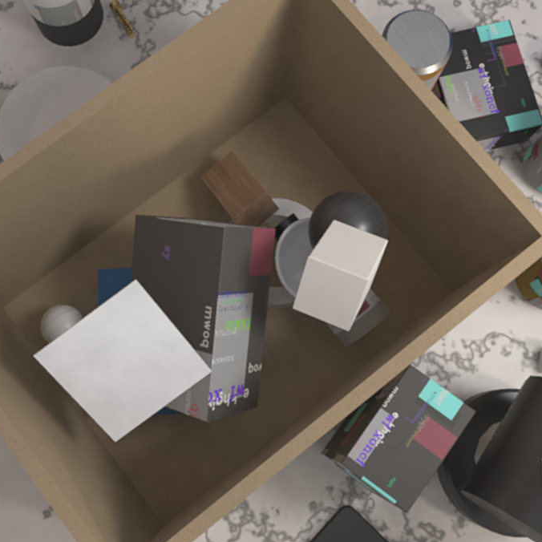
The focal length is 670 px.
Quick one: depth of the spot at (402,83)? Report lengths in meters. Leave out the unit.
0.519
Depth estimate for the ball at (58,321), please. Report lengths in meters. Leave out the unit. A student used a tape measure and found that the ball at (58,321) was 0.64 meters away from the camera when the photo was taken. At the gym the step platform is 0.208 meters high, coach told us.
0.64
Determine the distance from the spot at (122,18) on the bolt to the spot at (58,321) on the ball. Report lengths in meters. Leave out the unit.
0.351
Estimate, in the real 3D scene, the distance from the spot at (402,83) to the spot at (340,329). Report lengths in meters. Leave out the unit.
0.23
